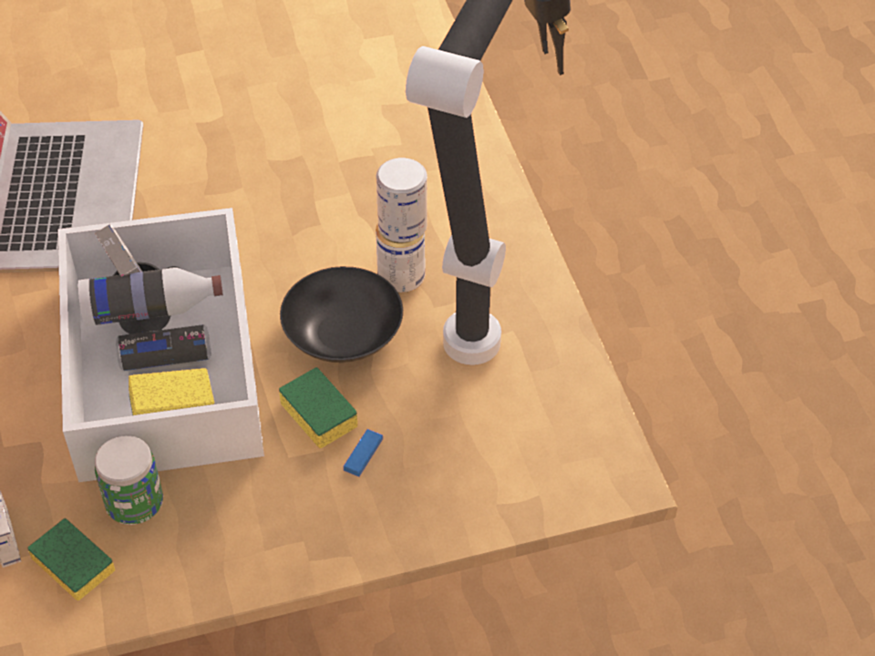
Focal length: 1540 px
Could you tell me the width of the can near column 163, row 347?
0.05 m
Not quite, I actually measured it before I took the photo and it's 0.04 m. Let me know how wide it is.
0.04 m
